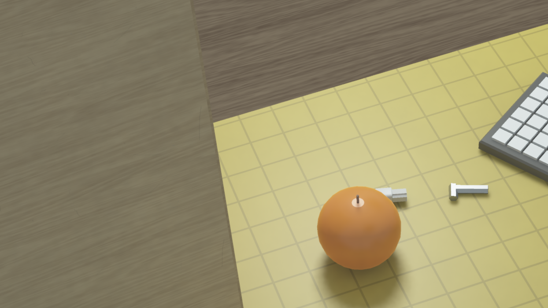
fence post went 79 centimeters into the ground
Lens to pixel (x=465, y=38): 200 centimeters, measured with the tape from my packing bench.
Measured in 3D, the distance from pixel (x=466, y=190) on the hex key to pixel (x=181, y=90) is 31.8 centimeters.
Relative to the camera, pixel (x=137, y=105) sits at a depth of 69.6 centimeters.
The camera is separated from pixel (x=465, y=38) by 200 centimeters.
